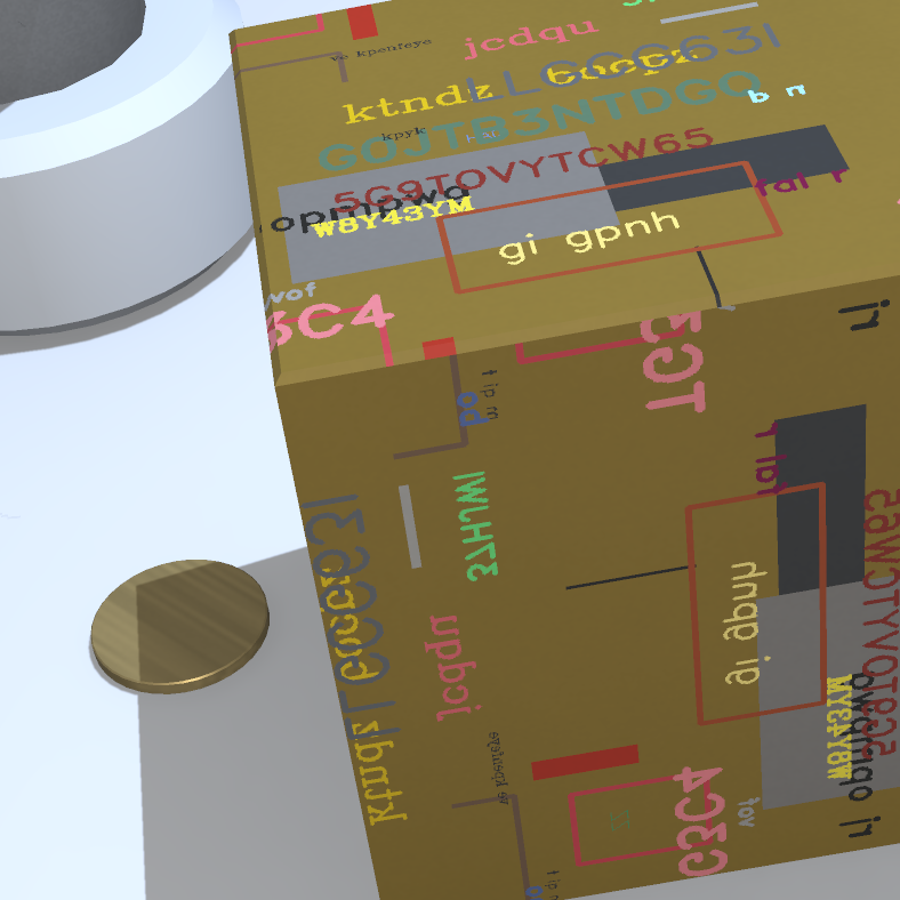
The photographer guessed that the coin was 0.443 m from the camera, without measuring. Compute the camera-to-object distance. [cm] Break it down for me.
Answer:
True size: about 2.3 cm
Endpoints: (92, 648), (266, 605)
Size in pixels = sqrt((266 - 92)^2 + (648 - 605)^2) = 179 px
Focal length: about 2160 px
Distance = focal length * true size / size in pixels = 2160 * 2.3 / 179 = 27.8 cm
